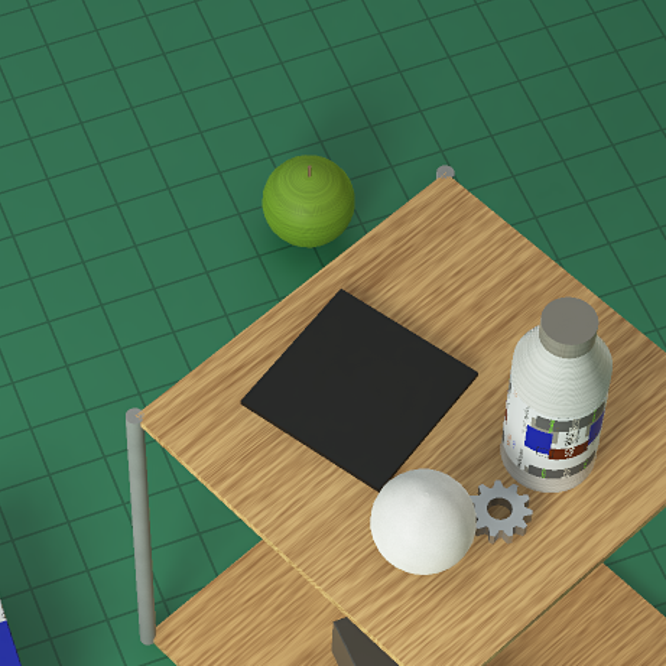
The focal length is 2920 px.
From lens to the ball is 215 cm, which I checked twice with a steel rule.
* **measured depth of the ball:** 215 cm
